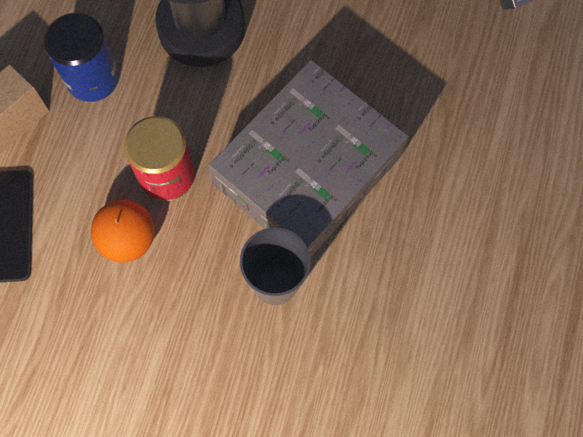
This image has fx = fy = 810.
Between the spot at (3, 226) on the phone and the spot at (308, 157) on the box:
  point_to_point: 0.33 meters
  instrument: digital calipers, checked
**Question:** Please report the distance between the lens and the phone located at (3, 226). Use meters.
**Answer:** 0.849

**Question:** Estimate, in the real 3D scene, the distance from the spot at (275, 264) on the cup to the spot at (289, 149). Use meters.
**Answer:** 0.121

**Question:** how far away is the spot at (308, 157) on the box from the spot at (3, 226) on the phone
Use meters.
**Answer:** 0.33

